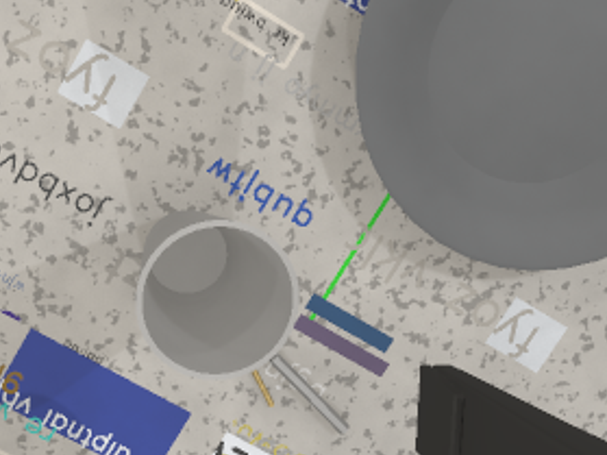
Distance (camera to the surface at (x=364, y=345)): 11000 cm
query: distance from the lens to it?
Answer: It looks closer to 50.1 cm, so I'd double-check that 11000 cm.
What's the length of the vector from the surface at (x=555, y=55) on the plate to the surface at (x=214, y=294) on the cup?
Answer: 24.5 cm.
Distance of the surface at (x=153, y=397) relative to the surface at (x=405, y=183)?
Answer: 19.9 cm.
